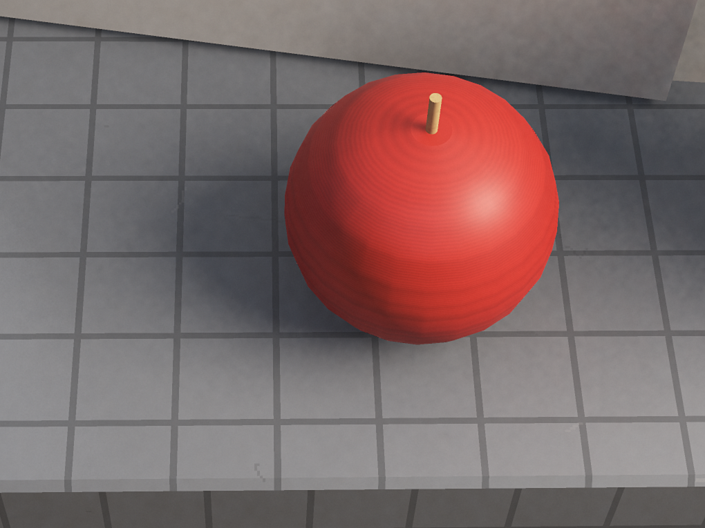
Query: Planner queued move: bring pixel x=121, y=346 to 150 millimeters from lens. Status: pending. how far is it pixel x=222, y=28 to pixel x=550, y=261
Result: about 102 millimeters
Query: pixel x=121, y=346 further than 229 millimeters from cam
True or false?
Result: true
